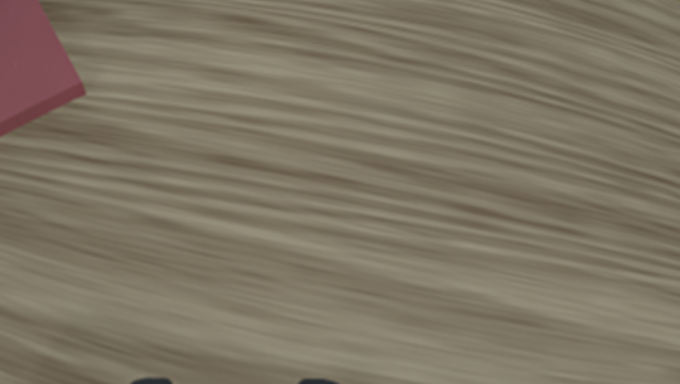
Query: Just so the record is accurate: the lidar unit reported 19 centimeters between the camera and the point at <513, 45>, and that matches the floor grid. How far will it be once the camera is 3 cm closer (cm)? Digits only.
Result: 16
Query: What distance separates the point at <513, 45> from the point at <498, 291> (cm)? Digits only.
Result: 10.1
